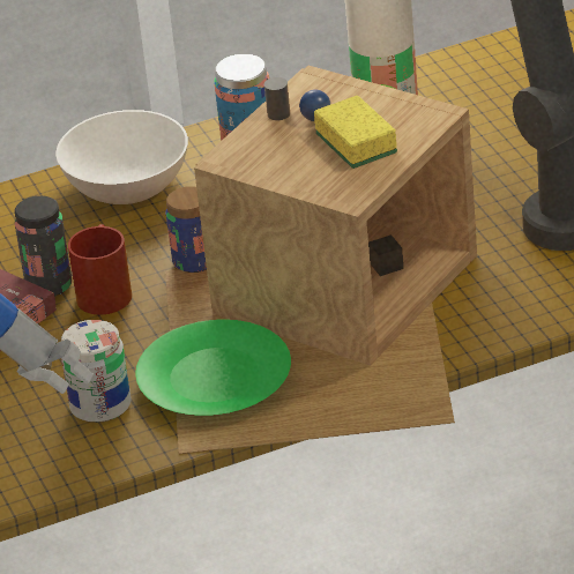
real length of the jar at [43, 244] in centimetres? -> about 12 cm
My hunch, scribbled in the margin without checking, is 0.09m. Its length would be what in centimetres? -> about 12 cm
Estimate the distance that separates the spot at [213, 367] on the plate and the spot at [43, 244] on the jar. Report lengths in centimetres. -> about 29 cm
